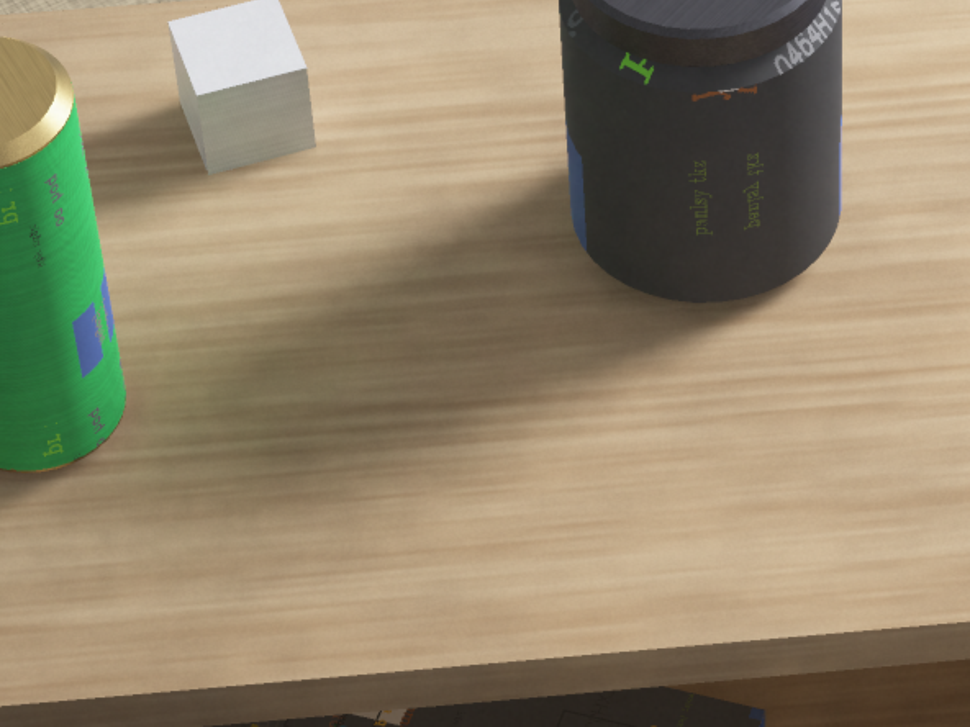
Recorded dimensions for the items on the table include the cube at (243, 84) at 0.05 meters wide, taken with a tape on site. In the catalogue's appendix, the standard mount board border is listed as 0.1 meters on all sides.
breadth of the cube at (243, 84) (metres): 0.05
